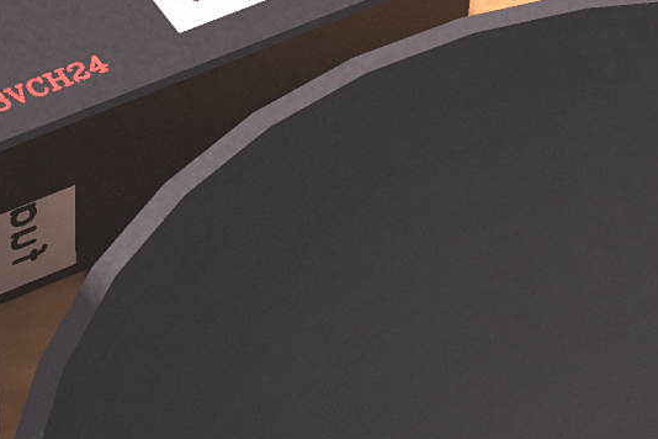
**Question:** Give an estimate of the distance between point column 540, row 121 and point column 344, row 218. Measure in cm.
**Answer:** 3 cm

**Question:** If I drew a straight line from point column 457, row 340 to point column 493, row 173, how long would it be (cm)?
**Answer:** 2 cm

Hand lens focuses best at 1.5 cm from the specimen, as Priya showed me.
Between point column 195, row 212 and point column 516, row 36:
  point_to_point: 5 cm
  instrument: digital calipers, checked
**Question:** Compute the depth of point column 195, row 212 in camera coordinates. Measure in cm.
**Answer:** 42 cm

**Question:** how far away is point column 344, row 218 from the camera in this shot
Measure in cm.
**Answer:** 44 cm

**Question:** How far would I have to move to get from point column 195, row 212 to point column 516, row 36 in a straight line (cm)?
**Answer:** 5 cm

